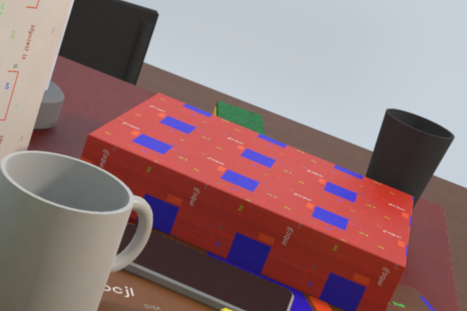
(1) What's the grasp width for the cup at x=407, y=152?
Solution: 0.066 m
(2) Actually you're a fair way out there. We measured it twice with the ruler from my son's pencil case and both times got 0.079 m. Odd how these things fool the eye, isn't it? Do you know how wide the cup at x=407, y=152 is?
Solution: 0.079 m
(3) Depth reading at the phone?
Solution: 0.857 m
